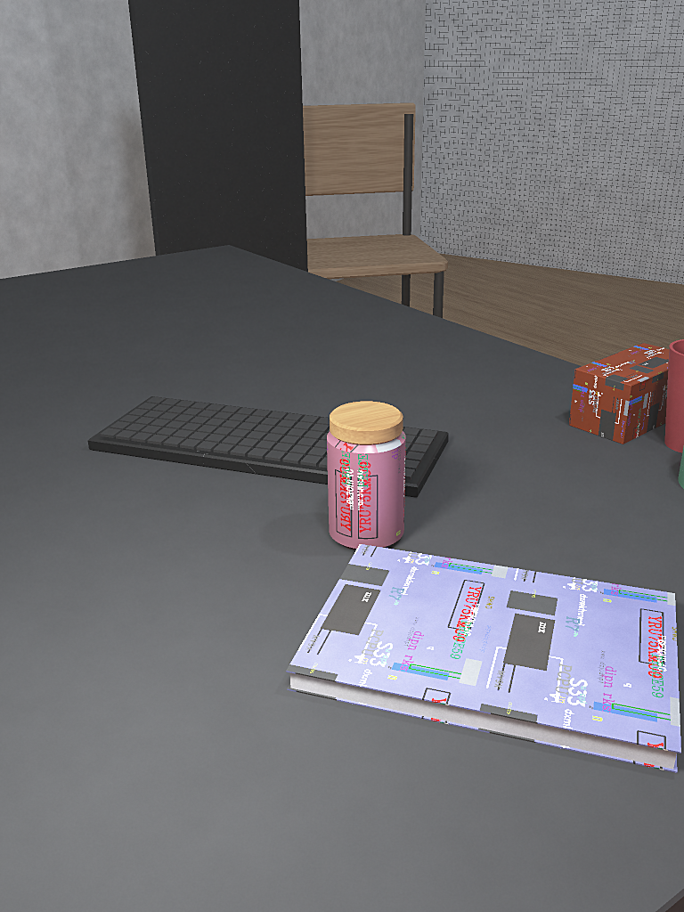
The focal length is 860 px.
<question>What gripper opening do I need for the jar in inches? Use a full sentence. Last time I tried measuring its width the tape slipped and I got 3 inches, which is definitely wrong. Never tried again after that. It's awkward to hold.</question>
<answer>The jar has a width of 2.5 inches.</answer>
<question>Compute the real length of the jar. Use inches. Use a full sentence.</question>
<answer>The true length of the jar, not its pixel size, is 4.6 inches.</answer>
